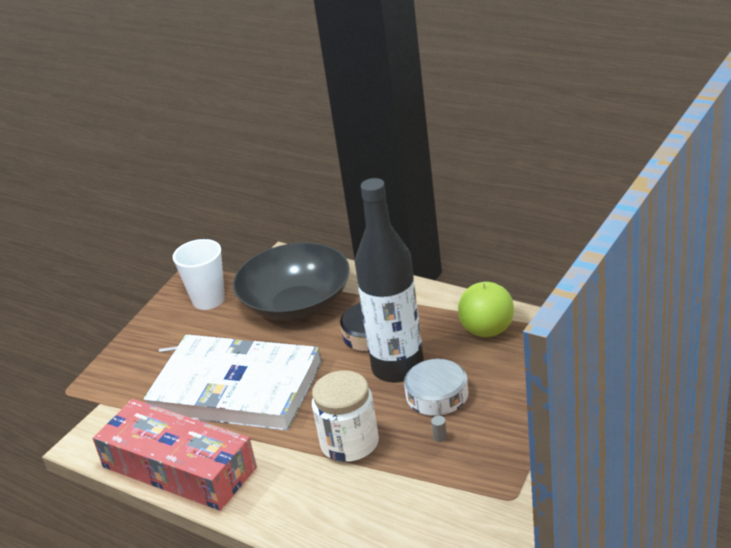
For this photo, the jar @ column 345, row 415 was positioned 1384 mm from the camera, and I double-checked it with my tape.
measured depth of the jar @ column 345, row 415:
1384 mm
